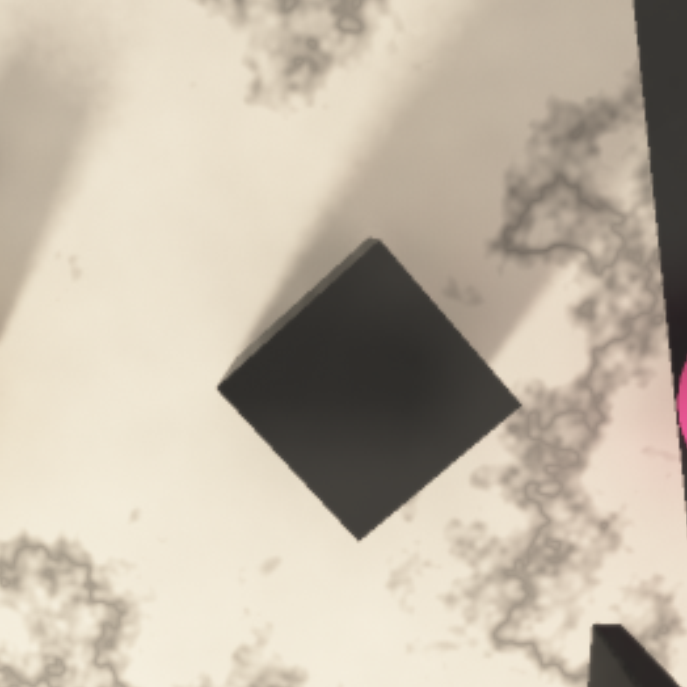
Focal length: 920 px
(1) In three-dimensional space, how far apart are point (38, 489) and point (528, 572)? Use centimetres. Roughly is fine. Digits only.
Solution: 16
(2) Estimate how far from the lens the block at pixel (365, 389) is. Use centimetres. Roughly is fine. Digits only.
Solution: 23
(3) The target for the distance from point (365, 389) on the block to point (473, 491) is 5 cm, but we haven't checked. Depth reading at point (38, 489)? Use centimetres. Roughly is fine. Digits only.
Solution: 29
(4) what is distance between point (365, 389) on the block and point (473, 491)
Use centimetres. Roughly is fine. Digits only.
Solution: 8
